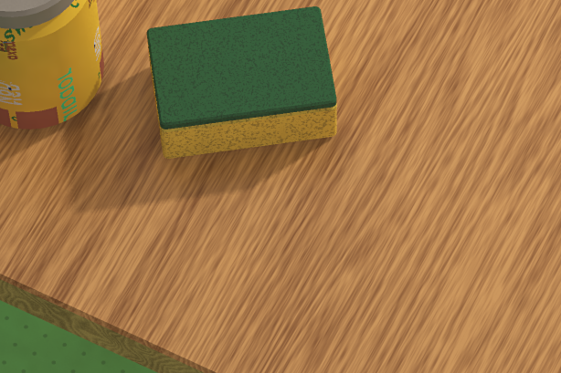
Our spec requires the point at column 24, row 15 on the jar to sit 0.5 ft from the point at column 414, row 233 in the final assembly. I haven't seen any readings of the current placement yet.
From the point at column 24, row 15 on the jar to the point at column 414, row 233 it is 0.8 ft.
